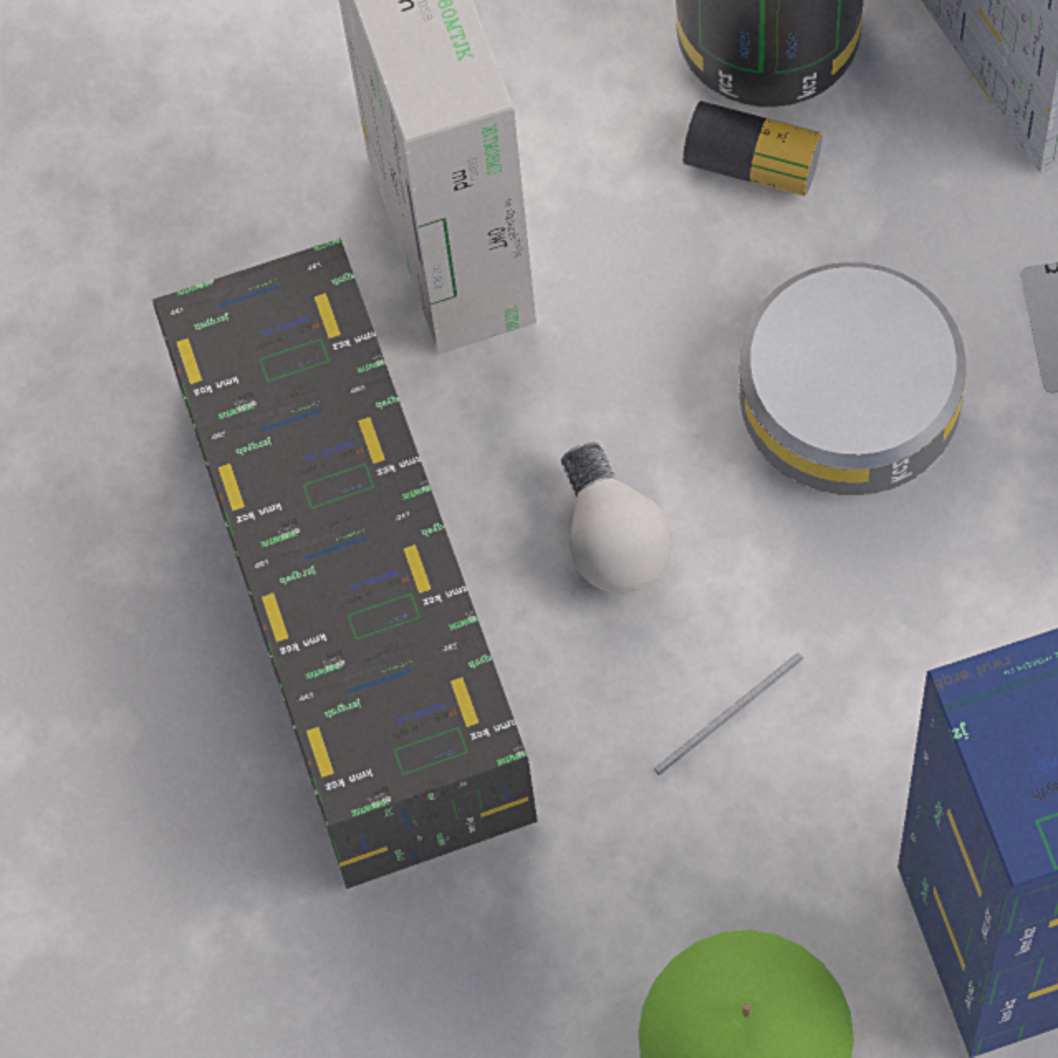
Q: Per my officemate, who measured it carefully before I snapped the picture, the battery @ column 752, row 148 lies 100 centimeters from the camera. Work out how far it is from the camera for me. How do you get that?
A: Distance = 100.0 cm, as given
There's nothing to calculate: the depth is 100.0 cm.
